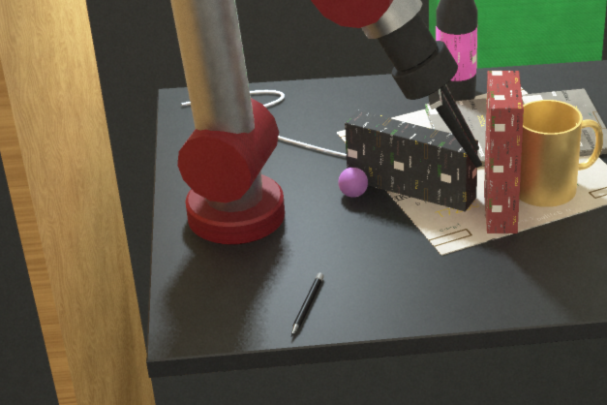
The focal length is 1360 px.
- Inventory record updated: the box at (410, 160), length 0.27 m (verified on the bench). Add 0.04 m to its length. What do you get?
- 0.31 m
